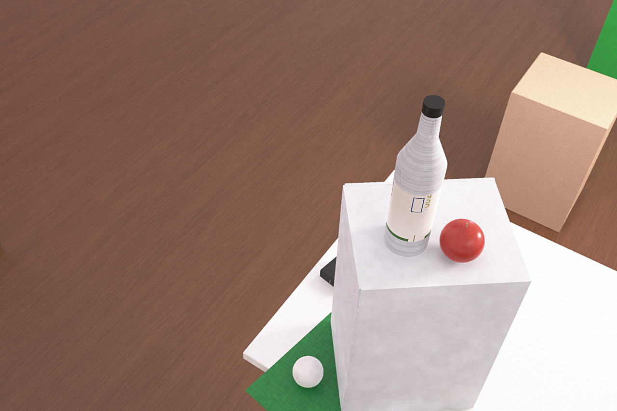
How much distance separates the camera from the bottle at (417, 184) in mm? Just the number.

1008

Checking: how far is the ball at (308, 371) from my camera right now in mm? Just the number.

1433

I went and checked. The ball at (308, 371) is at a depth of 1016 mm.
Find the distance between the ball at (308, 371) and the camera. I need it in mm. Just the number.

1016

